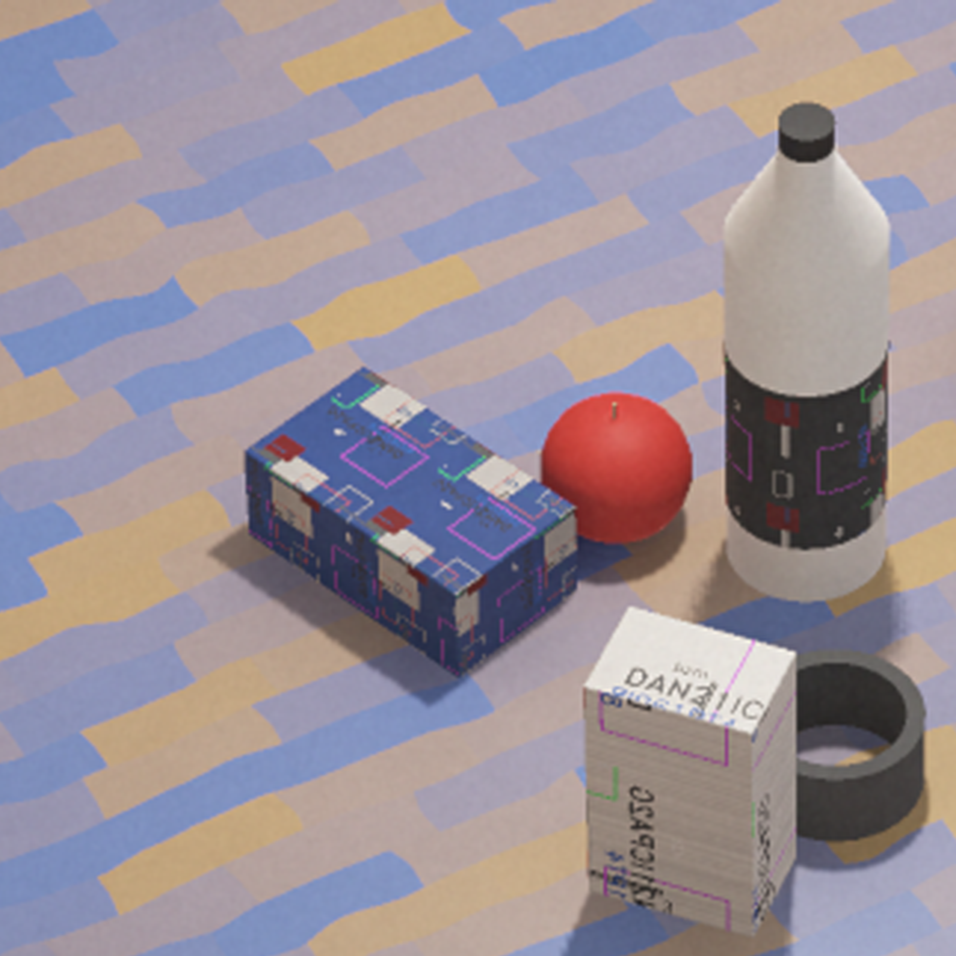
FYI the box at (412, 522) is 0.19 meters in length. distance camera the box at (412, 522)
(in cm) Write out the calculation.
Physical size ≈ 19.0 cm (given)
Edge pixels: (280, 430), (543, 611)
Apparent size = sqrt((543 - 280)^2 + (611 - 430)^2) = 319 px
Focal length ≈ 8110 px
Depth = focal length * physical size / apparent size = 8110 * 19.0 / 319 = 483.0 cm
